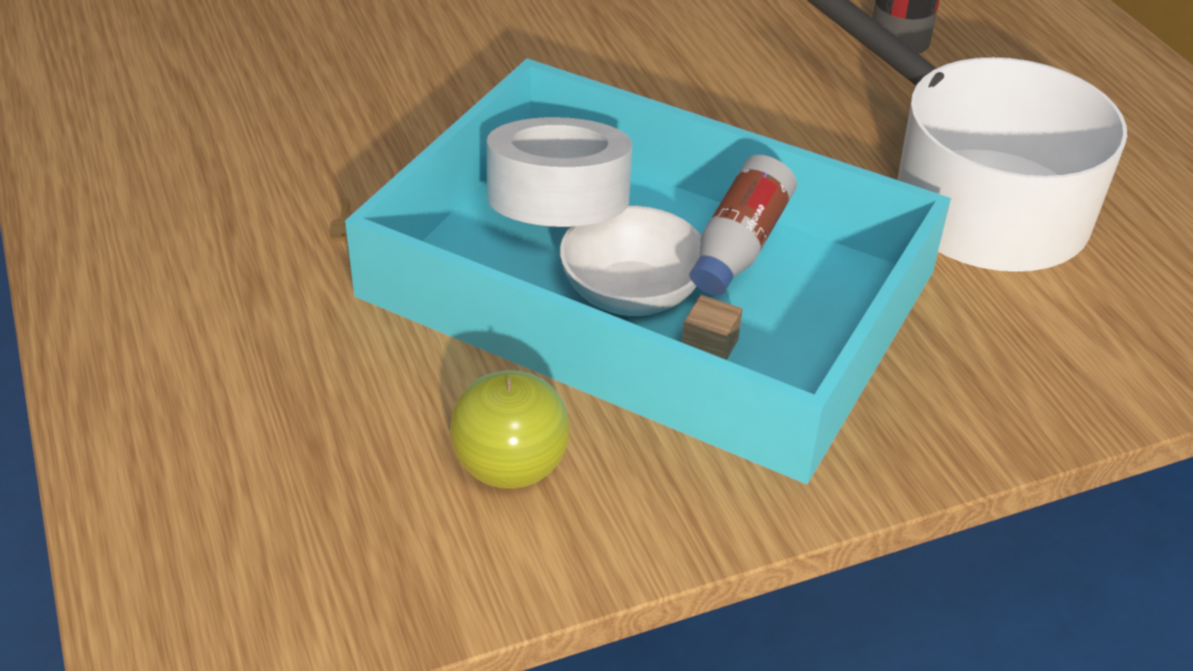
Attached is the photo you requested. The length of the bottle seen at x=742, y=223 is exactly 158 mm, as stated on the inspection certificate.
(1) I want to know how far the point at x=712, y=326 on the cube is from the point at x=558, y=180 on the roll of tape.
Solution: It comes to 219 mm.
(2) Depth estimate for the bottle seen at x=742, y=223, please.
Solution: The depth is 1421 mm.
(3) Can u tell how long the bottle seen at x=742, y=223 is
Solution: 158 mm end to end.
